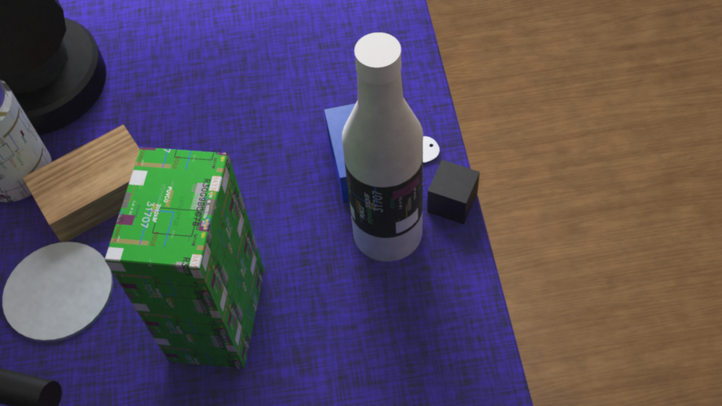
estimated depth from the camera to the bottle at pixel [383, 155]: 619 mm
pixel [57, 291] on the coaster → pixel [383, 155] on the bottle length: 318 mm
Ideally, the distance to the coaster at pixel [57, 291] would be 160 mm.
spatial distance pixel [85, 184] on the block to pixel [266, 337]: 213 mm
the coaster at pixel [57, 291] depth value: 740 mm
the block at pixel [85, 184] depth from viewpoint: 763 mm
